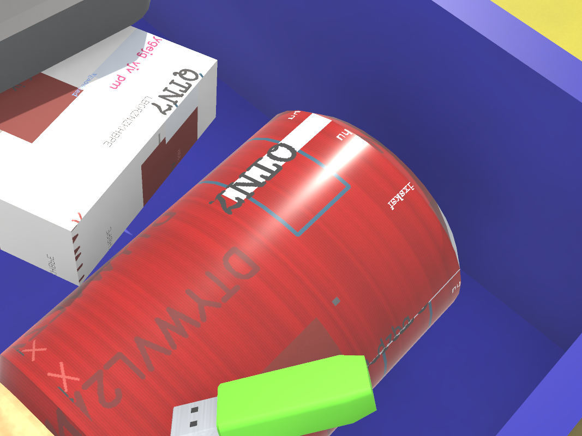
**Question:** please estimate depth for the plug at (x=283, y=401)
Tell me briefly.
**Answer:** Around 219 mm.

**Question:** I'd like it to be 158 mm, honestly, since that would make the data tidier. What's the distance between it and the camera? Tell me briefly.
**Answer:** About 219 mm.

